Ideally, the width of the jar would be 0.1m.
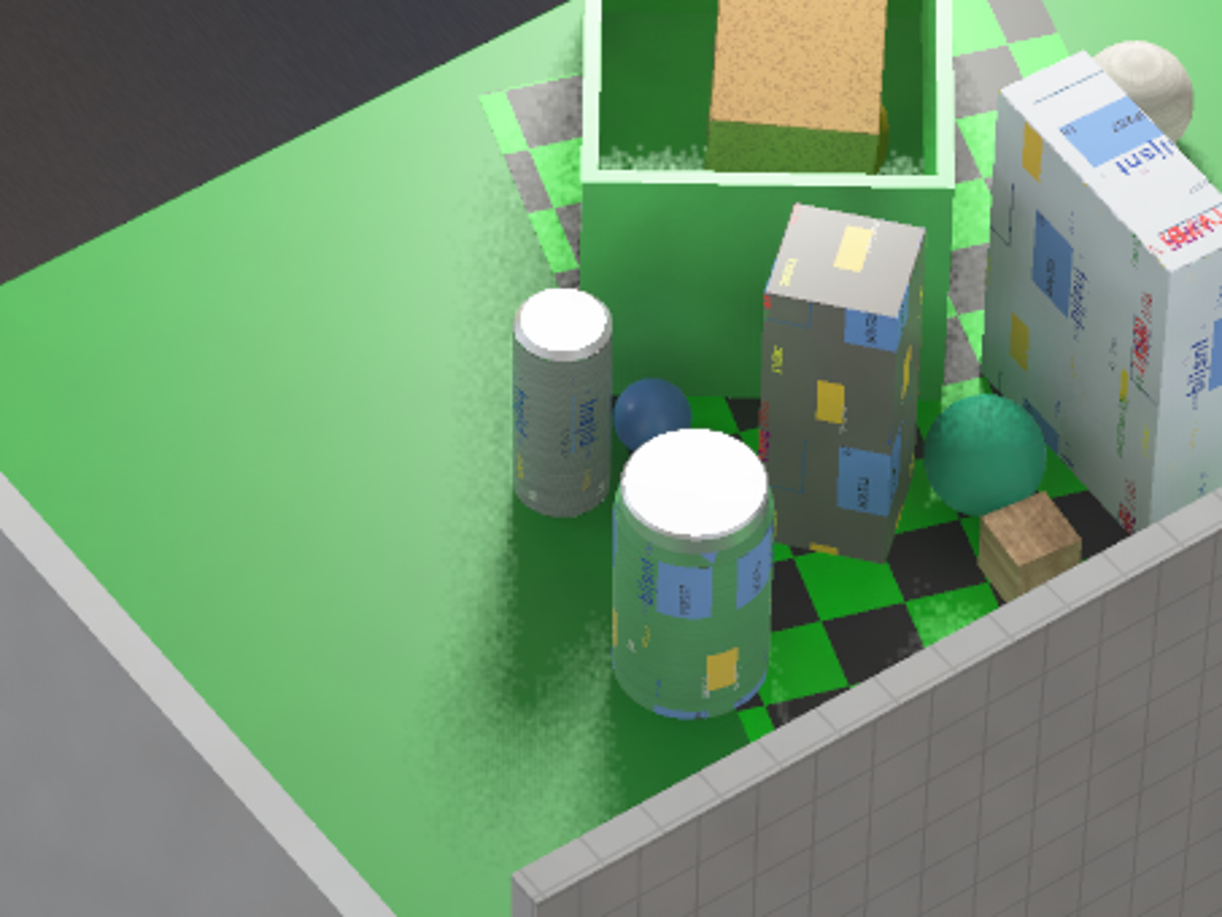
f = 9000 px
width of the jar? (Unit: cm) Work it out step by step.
Depth ≈ 472.3 cm
Edges: (613, 574), (770, 574)
Span in pixels = 770 - 613 = 157 px
Real span = depth · span in pixels / focal length = 472.3 · 157 / 9000 = 8.2 cm
